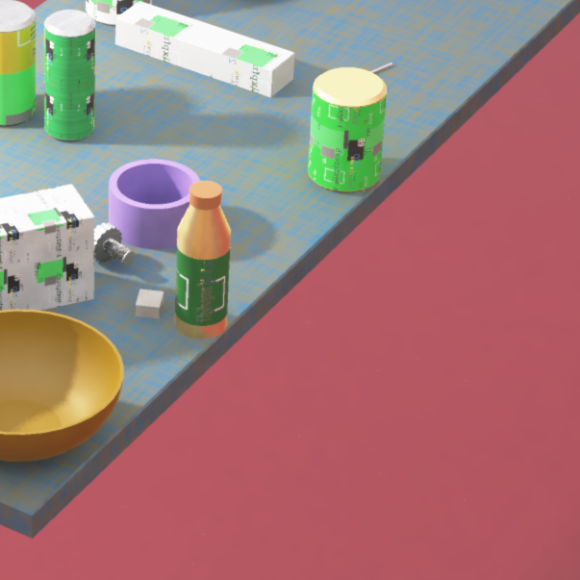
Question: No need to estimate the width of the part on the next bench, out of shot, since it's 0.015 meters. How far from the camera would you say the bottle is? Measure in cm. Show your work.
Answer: Actual size ≈ 4.9 cm
Edges: (176, 258), (229, 260)
Size in pixels = √((229 - 176)² + (260 - 258)²) = 53 px
Focal length ≈ 2770 px
Distance from the camera = focal length · actual size / size in pixels = 2770 · 4.9 / 53 = 256.1 cm
